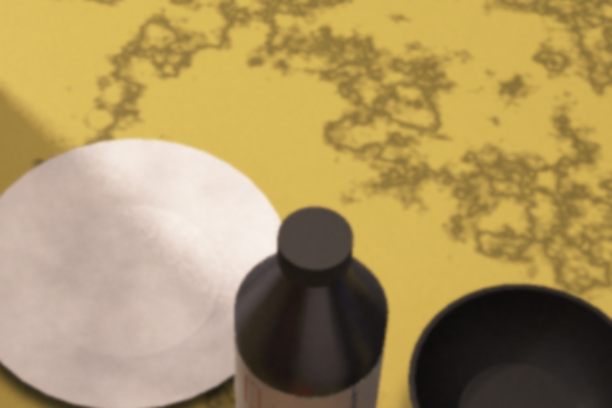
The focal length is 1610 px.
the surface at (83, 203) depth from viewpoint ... 84 centimeters
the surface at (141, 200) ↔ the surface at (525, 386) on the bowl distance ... 22 centimeters
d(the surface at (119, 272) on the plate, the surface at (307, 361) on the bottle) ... 20 centimeters
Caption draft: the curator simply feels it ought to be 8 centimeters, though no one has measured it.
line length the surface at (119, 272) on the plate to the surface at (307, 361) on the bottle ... 20 centimeters
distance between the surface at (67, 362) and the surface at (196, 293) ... 8 centimeters
